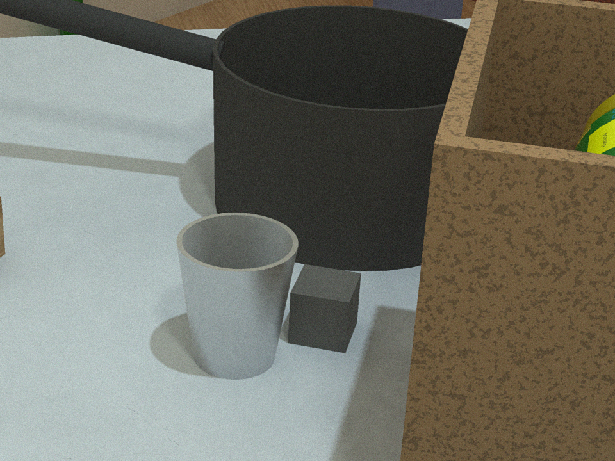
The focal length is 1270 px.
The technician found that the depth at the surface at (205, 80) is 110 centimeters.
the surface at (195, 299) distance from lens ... 69 centimeters
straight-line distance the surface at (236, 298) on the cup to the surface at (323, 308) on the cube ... 7 centimeters
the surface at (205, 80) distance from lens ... 110 centimeters
